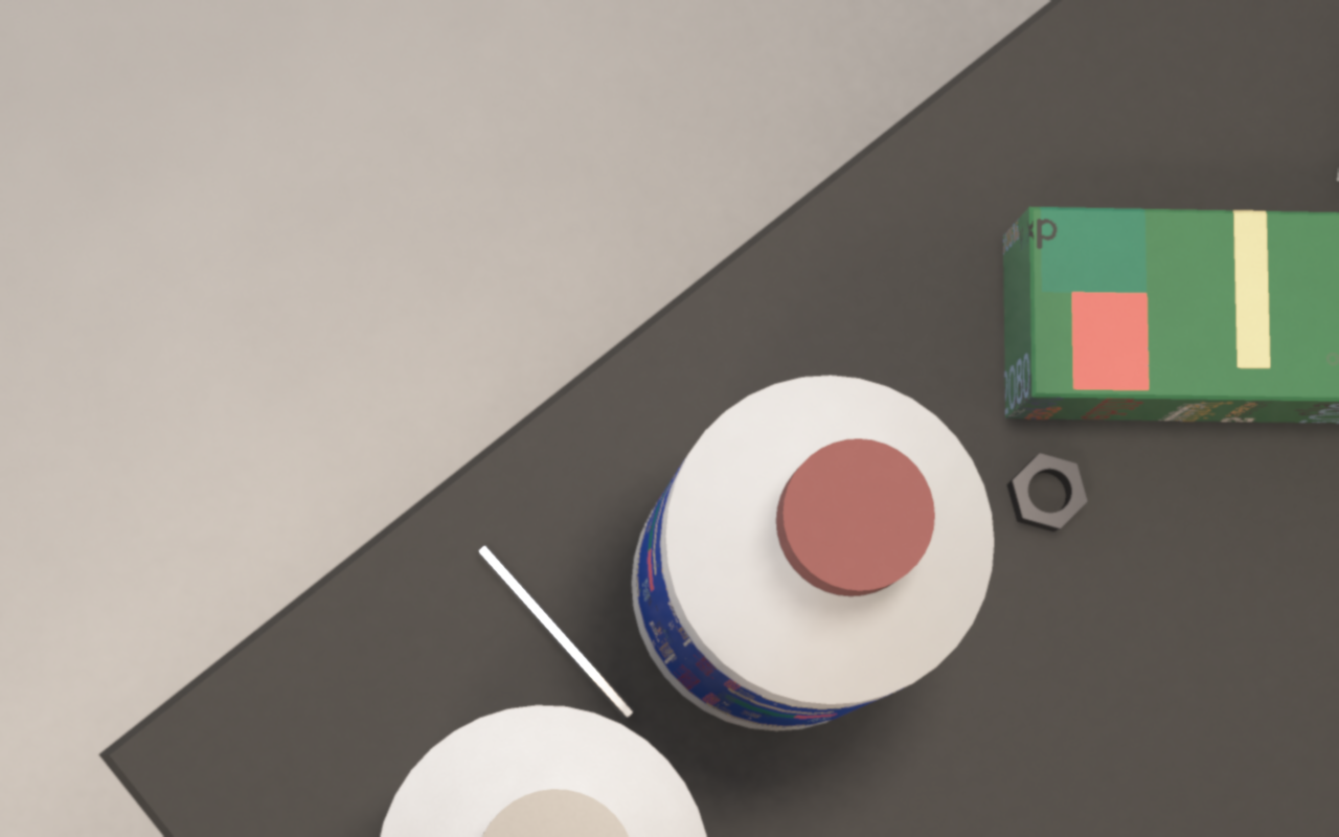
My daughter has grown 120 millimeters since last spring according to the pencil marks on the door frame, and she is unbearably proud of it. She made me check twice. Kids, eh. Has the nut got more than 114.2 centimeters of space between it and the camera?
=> No.
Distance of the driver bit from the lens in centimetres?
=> 79.9 centimeters.
